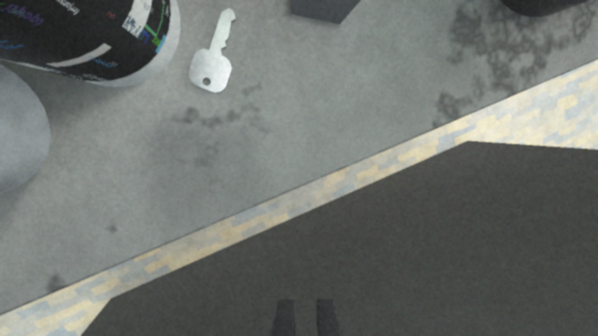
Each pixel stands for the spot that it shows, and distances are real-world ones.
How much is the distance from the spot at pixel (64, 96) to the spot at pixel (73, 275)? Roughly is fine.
9 cm
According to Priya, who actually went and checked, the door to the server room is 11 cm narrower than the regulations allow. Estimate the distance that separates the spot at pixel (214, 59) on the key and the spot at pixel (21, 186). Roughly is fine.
11 cm
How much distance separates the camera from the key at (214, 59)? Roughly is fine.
12 cm
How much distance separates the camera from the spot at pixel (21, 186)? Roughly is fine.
12 cm
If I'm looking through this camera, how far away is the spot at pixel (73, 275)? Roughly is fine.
13 cm
